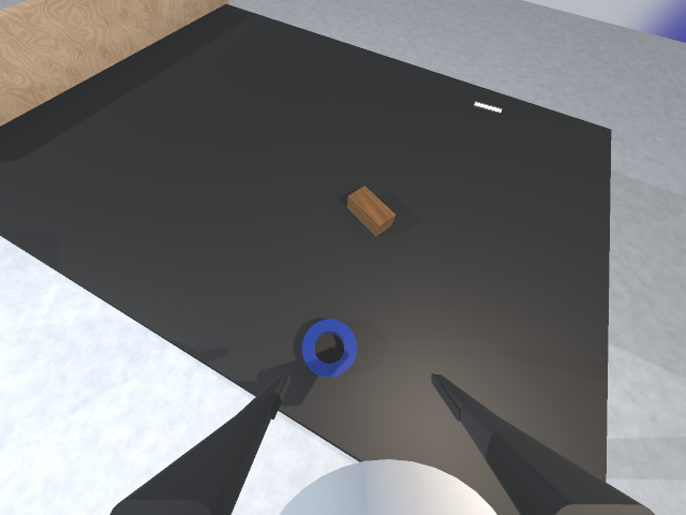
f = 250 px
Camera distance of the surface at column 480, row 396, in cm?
The camera is 26.4 centimeters from the surface at column 480, row 396.
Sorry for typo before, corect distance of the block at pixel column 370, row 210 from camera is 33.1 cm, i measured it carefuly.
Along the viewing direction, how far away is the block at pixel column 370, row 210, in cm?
Based on your figure, 33.1 centimeters.
